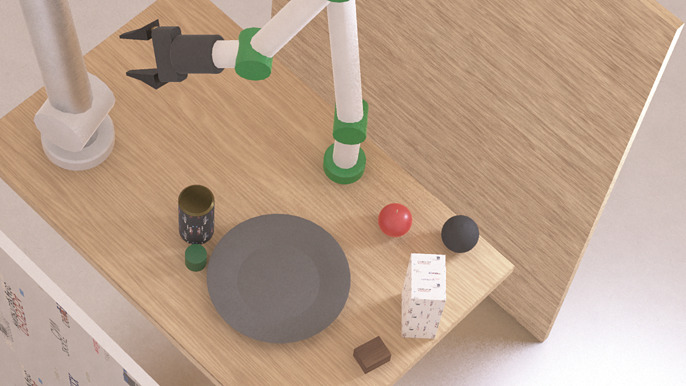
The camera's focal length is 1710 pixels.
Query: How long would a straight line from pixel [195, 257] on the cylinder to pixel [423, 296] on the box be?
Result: As the crow flies, pixel [195, 257] on the cylinder to pixel [423, 296] on the box is 0.4 m.
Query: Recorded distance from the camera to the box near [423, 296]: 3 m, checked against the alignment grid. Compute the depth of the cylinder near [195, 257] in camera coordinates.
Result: Relative to the camera, the cylinder near [195, 257] sits at a depth of 3.2 m.
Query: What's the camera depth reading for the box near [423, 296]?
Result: The distance between the lens and the box near [423, 296] is 3 m.
